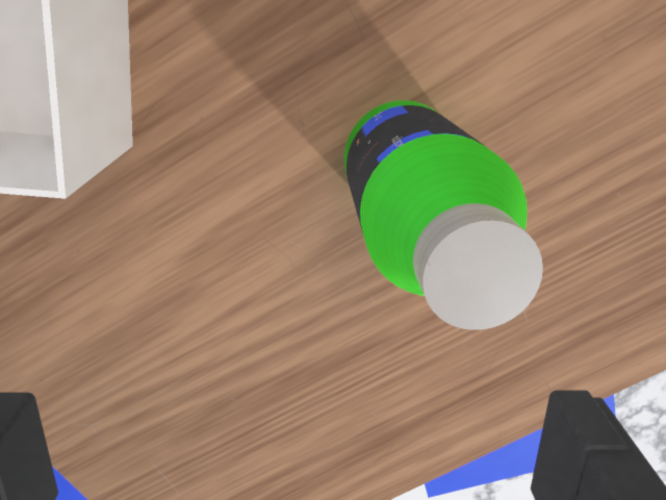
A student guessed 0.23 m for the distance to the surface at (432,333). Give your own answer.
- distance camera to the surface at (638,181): 0.264 m
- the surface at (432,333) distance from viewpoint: 0.291 m
